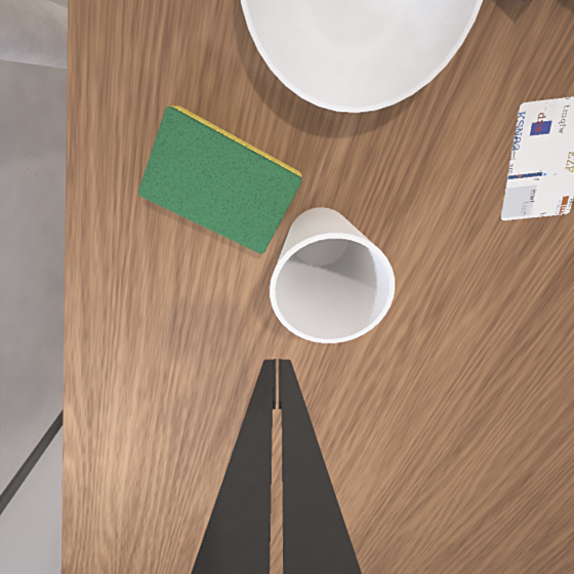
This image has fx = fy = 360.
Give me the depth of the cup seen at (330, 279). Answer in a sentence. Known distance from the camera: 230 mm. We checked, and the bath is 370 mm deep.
It's 230 mm away.
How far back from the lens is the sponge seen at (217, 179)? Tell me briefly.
203 mm from the camera.
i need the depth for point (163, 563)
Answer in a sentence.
The depth is 425 mm.
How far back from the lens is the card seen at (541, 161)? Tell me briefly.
216 mm from the camera.
